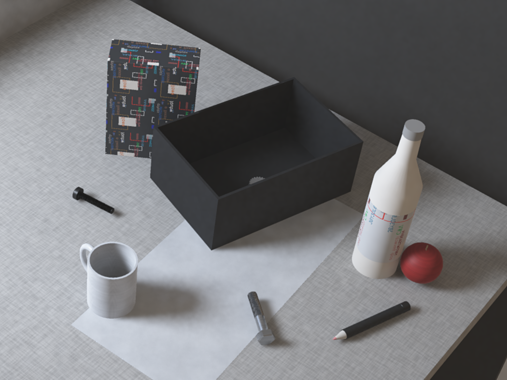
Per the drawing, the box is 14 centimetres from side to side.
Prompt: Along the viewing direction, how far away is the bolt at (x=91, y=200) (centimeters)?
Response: 163 centimetres

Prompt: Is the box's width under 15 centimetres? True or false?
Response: true

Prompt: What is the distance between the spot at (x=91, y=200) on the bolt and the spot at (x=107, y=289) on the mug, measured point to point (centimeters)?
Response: 23 centimetres

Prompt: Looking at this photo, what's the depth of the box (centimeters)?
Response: 163 centimetres

